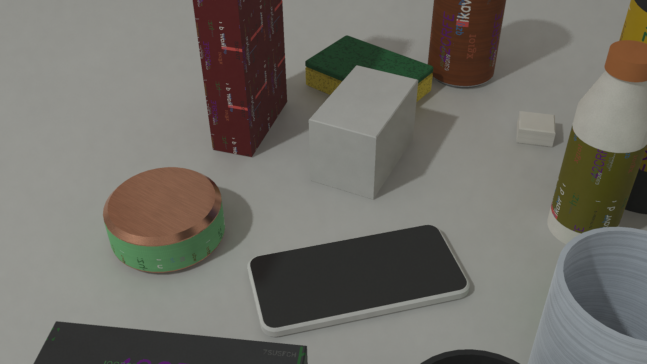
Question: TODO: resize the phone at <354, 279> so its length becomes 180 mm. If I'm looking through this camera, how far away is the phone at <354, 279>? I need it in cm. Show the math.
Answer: True size ≈ 14.4 cm
Opposite edges: (254, 298), (455, 257)
Apparent size = √((455 − 254)² + (298 − 257)²) = 205 px
Focal length ≈ 710 px
Distance = focal length × true size / apparent size = 710 × 14.4 / 205 = 49.9 cm
